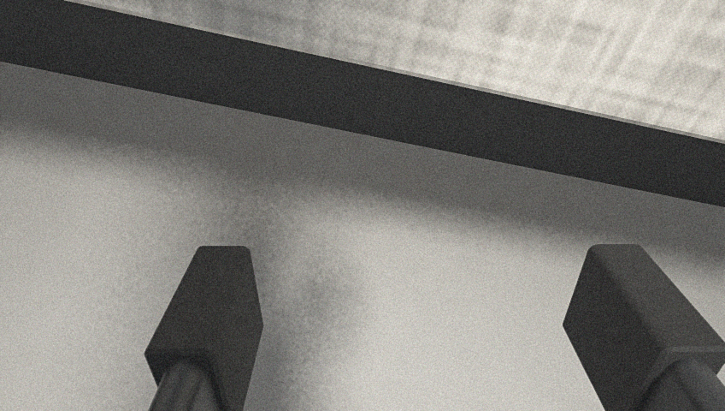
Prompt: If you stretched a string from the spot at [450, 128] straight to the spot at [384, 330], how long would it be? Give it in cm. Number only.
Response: 48.7

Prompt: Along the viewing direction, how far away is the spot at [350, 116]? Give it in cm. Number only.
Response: 84.2

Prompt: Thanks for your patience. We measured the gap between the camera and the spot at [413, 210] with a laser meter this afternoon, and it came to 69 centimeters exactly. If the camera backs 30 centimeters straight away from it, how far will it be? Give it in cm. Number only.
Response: 99

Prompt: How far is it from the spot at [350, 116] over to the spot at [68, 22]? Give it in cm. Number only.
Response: 51.3

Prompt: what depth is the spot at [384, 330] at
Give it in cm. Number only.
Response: 48.9

